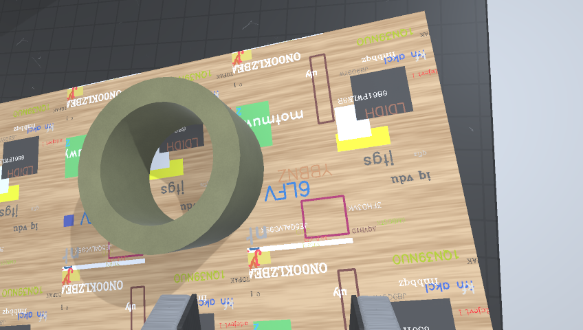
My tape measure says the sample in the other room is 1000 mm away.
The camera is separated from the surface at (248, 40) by 243 mm.
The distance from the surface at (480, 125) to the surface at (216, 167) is 169 mm.
